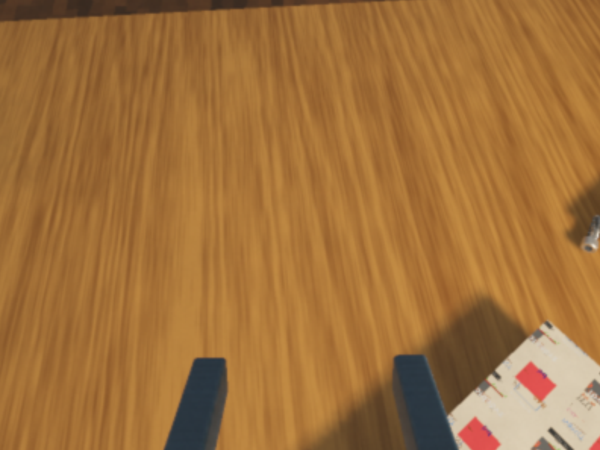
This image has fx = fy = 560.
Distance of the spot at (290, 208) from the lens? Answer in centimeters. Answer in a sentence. The depth of the spot at (290, 208) is 47.6 cm.
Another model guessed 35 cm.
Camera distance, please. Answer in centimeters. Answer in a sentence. Seen from the camera, the spot at (290, 208) lies at a depth of 47.6 cm.
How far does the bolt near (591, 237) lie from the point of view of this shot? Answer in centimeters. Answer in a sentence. The scene depth at the bolt near (591, 237) is 44.5 cm.
